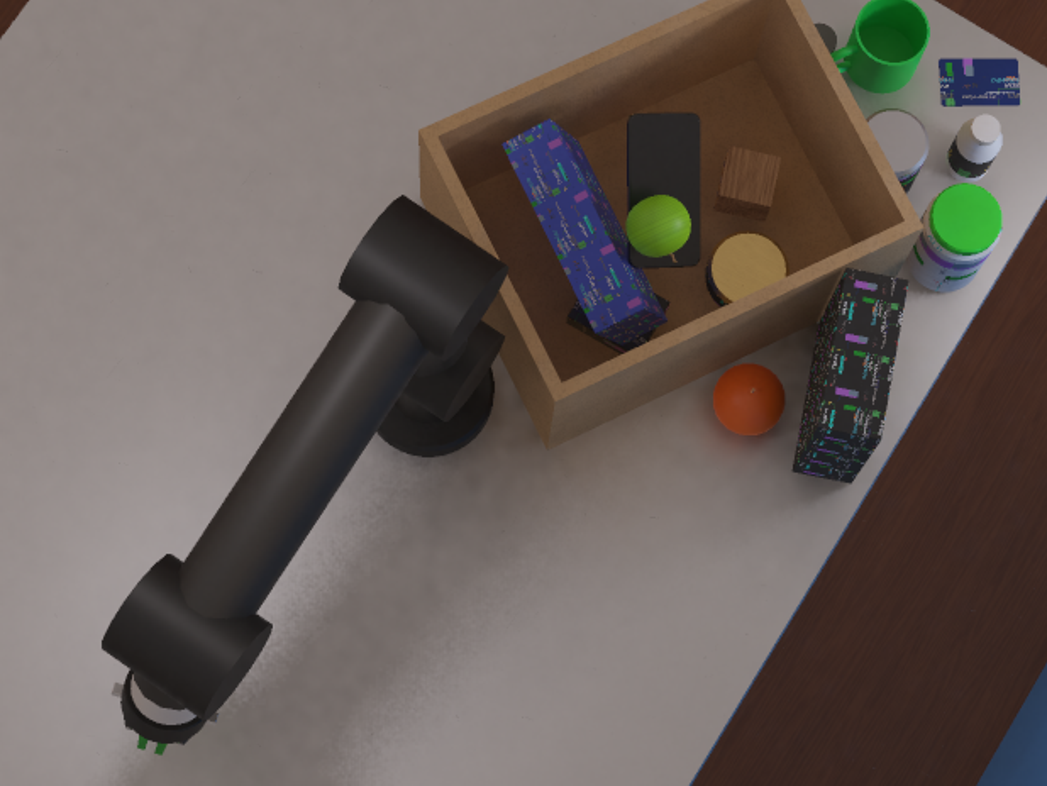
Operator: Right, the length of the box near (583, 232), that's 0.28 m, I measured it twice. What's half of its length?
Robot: 0.14 m
